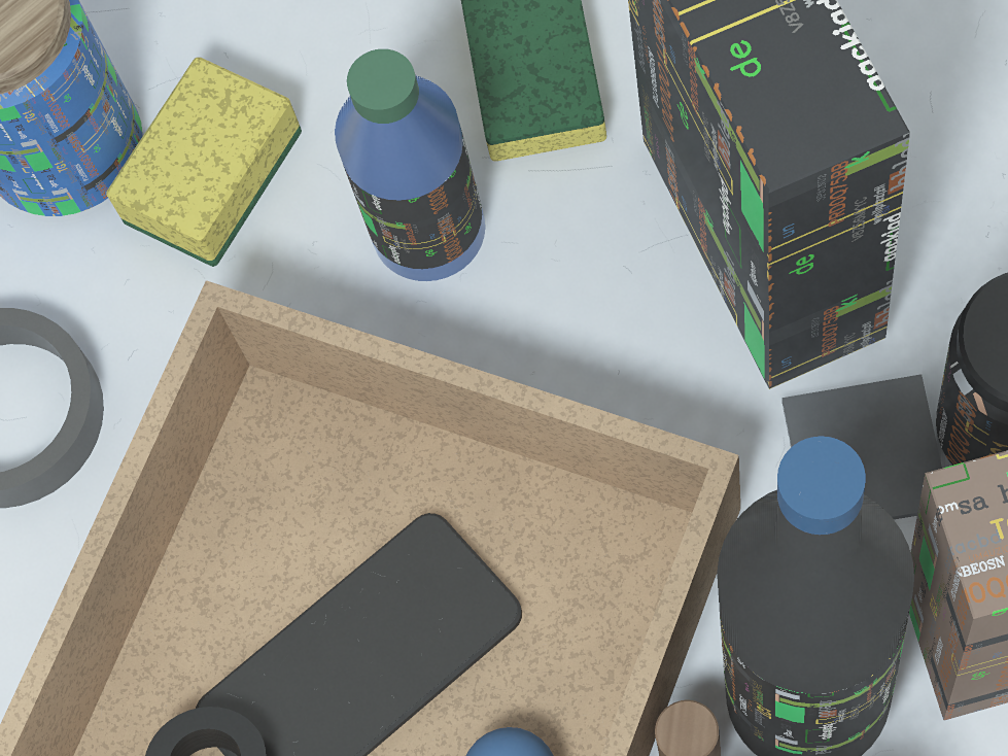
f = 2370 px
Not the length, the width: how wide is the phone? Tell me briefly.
About 71 mm.

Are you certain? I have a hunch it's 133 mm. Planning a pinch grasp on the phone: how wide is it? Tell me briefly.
71 mm wide.

